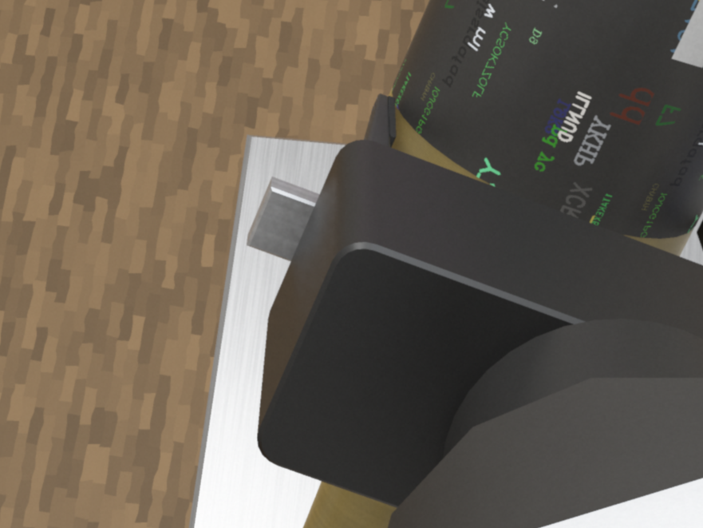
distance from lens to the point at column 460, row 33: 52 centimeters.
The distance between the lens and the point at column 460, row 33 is 52 centimeters.
